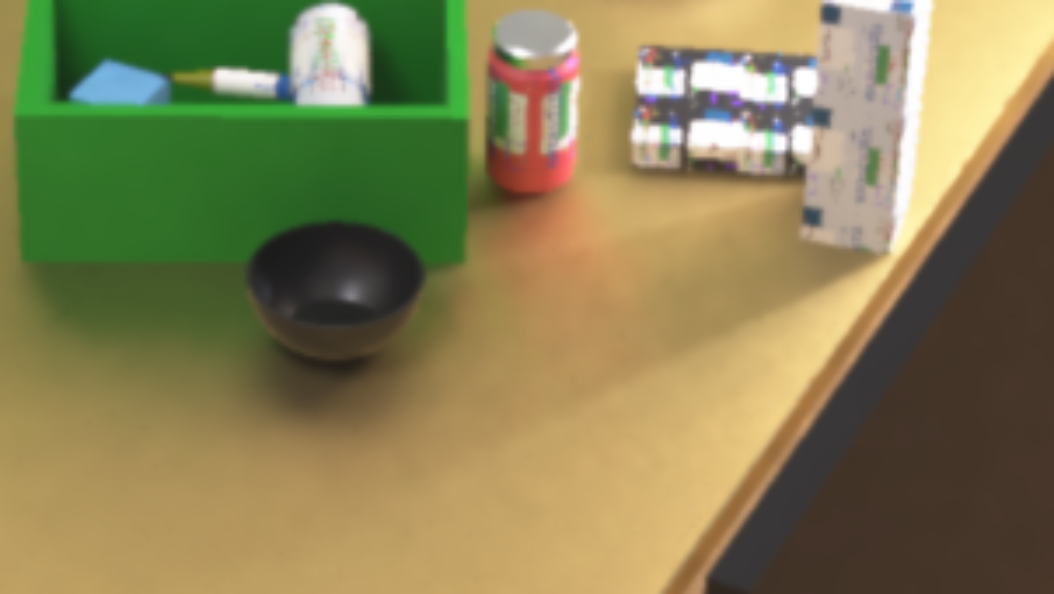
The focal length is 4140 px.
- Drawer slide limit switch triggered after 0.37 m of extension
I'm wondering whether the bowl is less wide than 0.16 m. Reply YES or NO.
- YES
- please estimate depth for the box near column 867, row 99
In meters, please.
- 2.75 m
